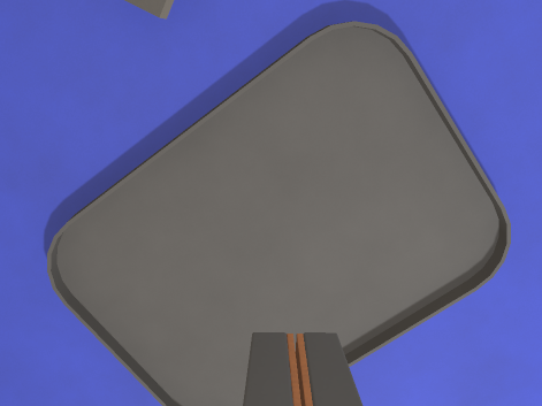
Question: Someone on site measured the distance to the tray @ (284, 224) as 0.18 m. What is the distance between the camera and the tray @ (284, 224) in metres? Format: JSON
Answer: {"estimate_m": 0.18}

